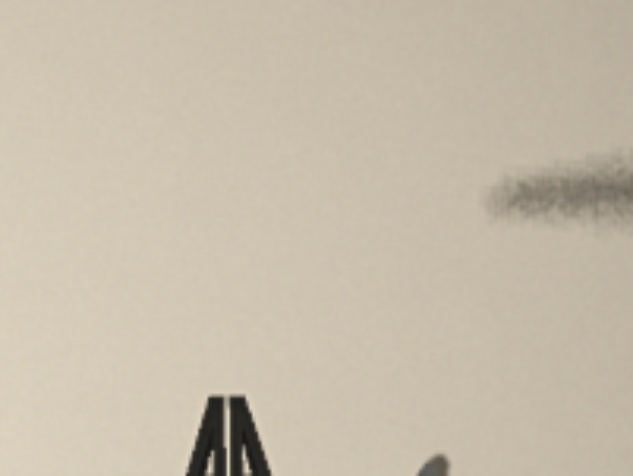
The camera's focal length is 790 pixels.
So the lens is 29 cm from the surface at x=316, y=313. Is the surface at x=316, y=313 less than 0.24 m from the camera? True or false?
False.

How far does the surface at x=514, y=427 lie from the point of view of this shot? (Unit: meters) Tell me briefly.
Depth: 0.288 m.

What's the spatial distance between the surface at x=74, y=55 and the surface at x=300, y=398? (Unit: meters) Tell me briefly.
Straight line: 0.161 m.

